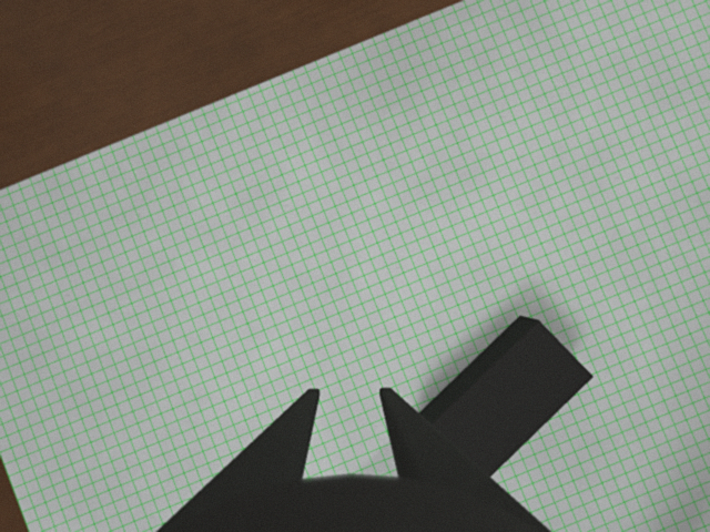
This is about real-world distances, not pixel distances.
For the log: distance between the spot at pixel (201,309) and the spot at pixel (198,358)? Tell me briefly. Just about 4.1 cm.
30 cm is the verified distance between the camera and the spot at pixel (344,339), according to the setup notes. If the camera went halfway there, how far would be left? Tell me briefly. Going by the figure you gave, it's 15 cm.
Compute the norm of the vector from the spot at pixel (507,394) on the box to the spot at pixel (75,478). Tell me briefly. It comes to 35.4 cm.
